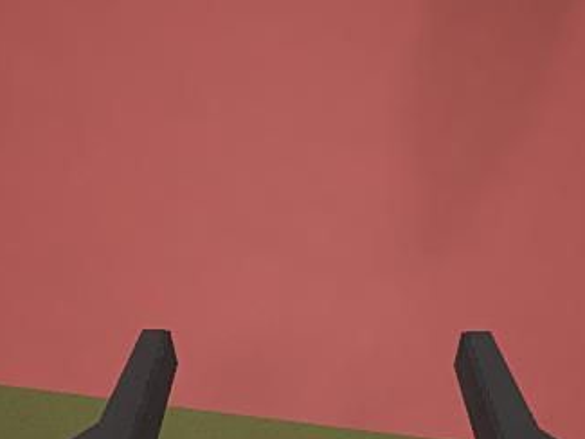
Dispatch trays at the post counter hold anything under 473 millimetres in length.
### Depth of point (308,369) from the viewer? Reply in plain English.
Close to 284 millimetres.

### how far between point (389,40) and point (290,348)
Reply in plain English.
Just about 172 millimetres.

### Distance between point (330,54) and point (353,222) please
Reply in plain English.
approx 78 millimetres

